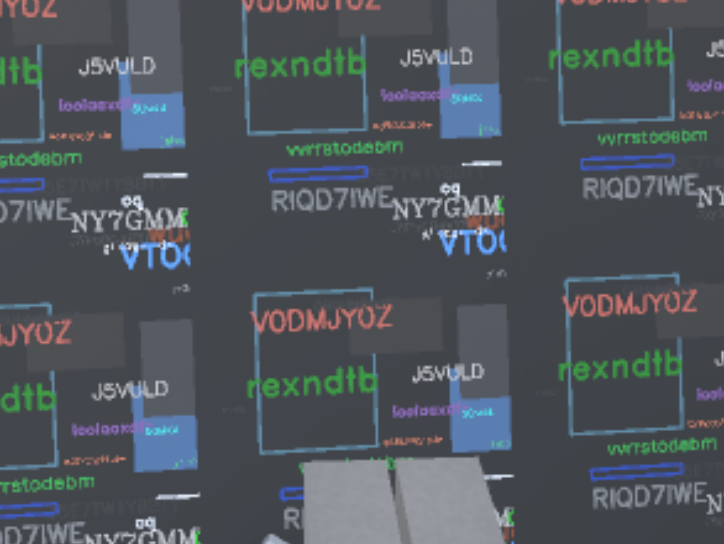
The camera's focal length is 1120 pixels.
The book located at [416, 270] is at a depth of 20.6 cm.
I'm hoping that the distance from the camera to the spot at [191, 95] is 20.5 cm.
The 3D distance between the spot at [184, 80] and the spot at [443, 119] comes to 4.8 cm.
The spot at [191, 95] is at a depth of 19.7 cm.
